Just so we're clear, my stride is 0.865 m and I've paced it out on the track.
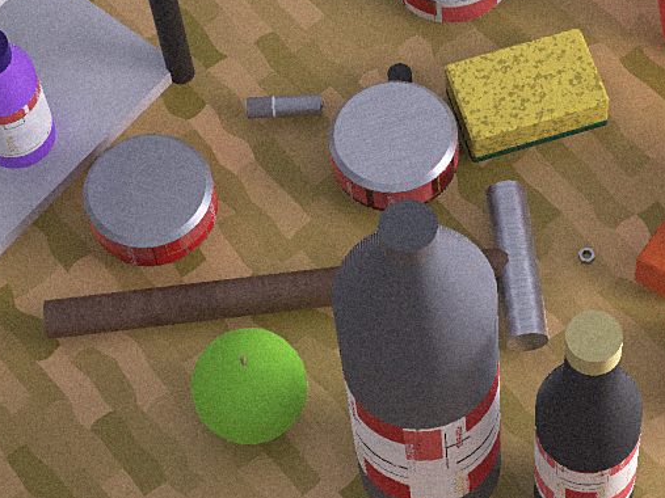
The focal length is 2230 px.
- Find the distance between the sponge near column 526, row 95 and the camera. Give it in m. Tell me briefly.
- 1.464 m or so.
